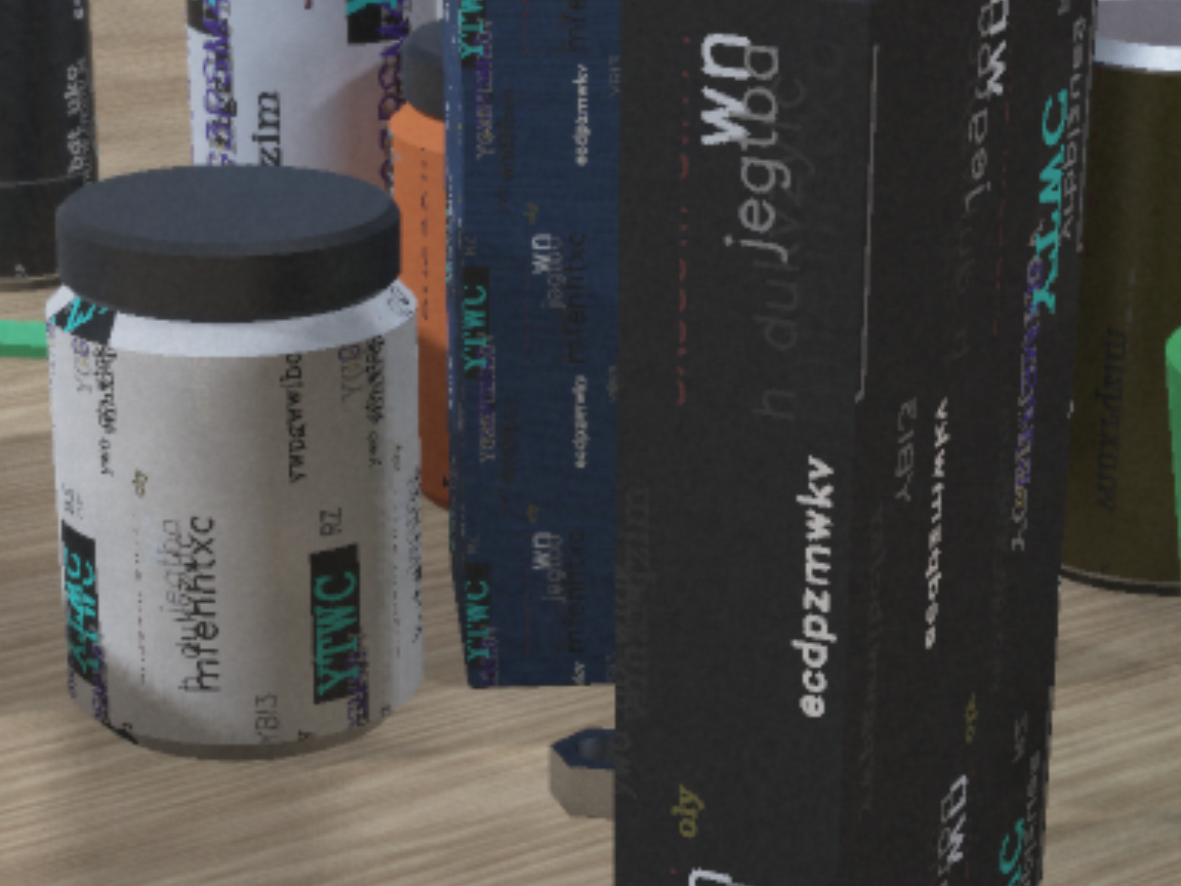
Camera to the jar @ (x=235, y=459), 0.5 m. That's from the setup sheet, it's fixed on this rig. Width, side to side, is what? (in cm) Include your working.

Distance from the camera = 50.0 cm (as stated)
Endpoints: (55, 464), (415, 458)
Span in pixels = sqrt((415 - 55)**2 + (464 - 458)**2) = 360 px
Focal length ~ 3310 px
Actual span = distance from the camera * span in pixels / focal length = 50.0 * 360 / 3310 = 5.4 cm
